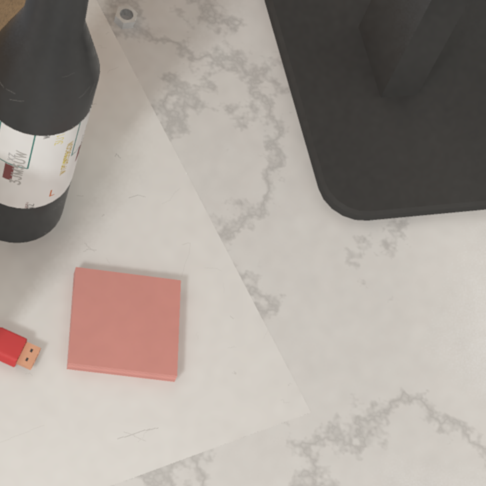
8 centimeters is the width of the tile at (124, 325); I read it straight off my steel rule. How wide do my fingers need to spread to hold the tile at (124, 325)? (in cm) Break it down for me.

Real span ≈ 8.0 cm (from the question)
So the width is 8.0 cm.
